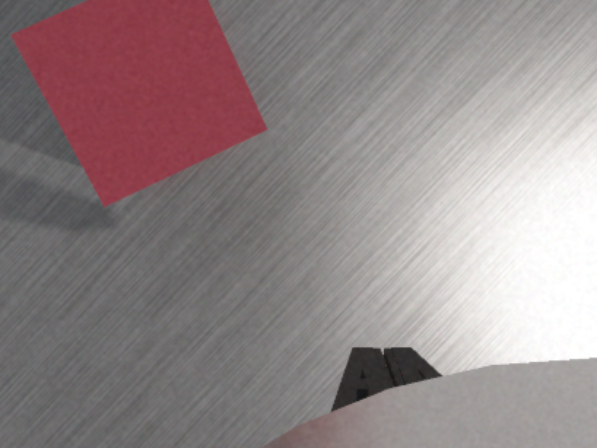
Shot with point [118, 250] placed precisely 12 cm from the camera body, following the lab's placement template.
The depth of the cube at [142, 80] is 8.6 cm.
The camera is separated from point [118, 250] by 12 cm.
